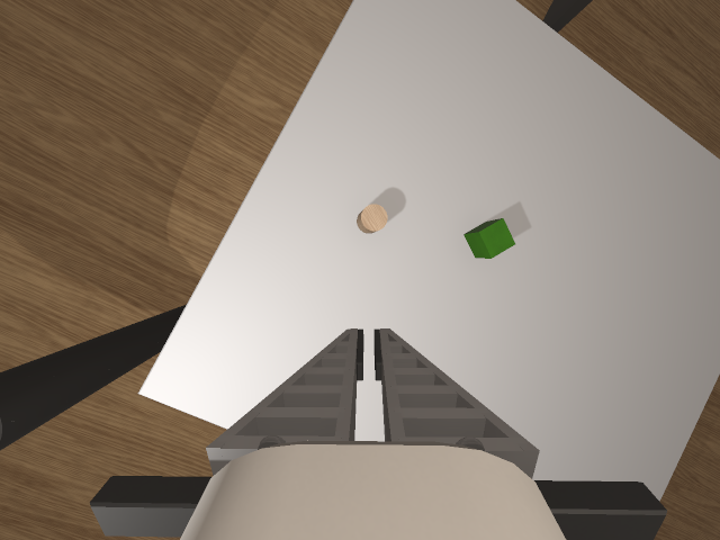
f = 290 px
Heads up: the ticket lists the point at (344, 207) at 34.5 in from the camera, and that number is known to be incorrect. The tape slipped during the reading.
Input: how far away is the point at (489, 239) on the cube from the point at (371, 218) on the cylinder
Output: About 6.5 in.
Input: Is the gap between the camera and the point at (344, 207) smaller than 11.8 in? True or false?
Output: False.
